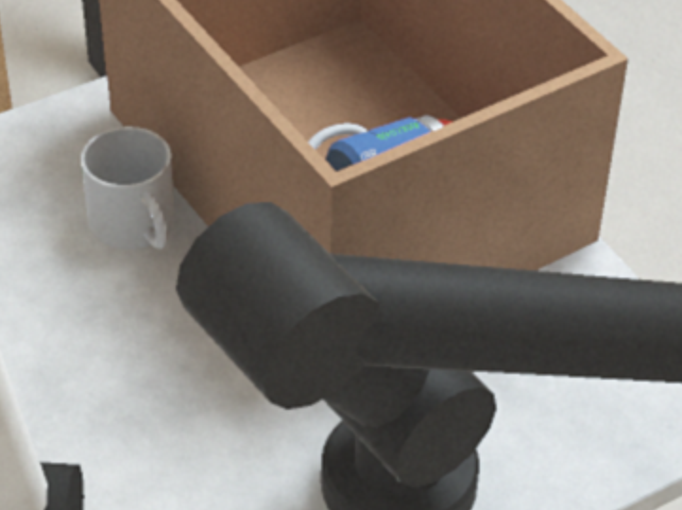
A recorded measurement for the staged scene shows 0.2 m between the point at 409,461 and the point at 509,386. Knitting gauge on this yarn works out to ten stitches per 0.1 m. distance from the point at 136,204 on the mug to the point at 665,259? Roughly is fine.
1.2 m
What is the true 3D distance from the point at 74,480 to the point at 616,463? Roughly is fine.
0.4 m
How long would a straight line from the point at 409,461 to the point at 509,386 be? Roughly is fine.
0.2 m
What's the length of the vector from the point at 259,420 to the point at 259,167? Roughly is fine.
0.2 m
